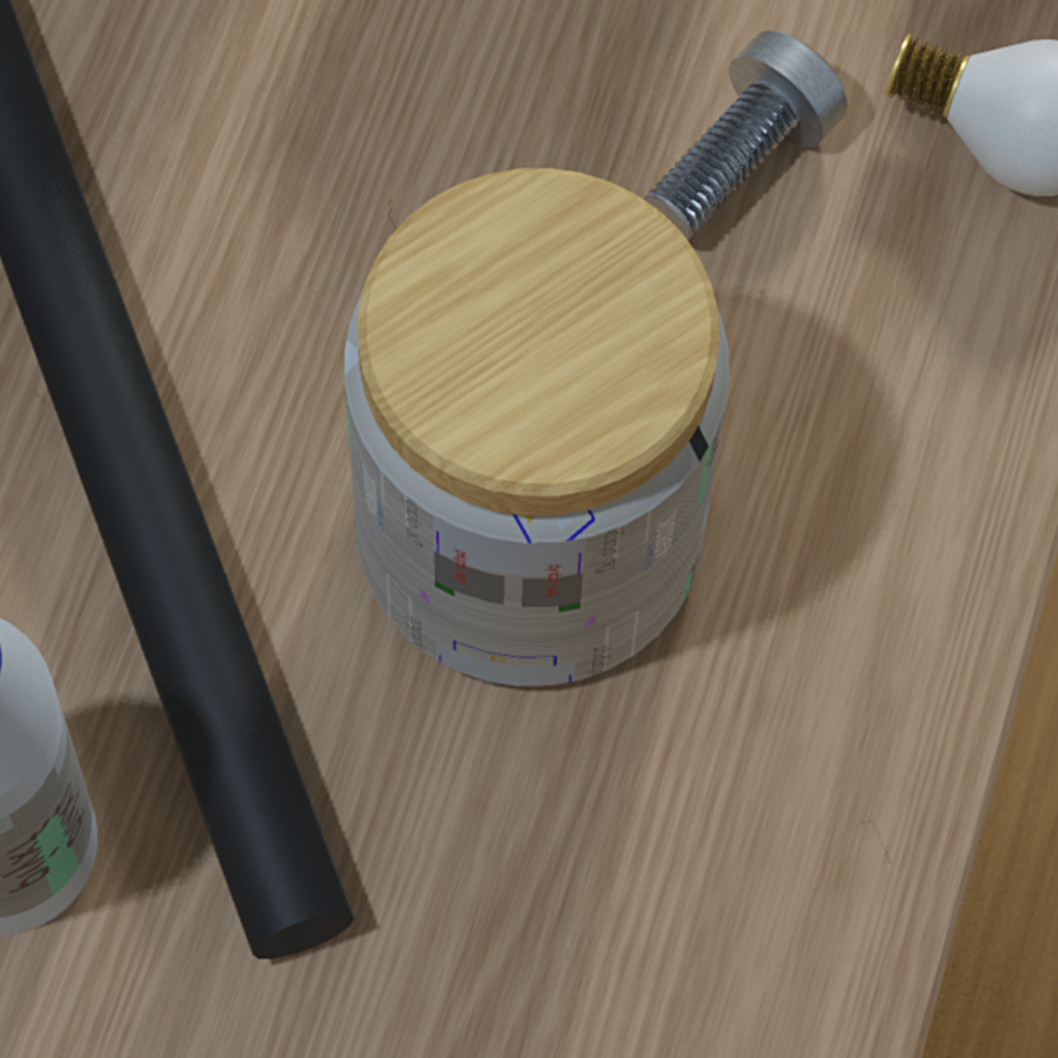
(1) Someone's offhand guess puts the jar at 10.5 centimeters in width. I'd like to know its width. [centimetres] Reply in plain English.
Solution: The span of the jar from edge to edge is 8.1 centimetres.
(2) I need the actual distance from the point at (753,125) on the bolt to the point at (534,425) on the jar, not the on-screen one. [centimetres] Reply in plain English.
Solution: Between the point at (753,125) on the bolt and the point at (534,425) on the jar, the distance is 16.6 centimetres.
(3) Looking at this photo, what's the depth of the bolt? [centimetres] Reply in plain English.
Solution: The depth of the bolt is 89.9 centimetres.
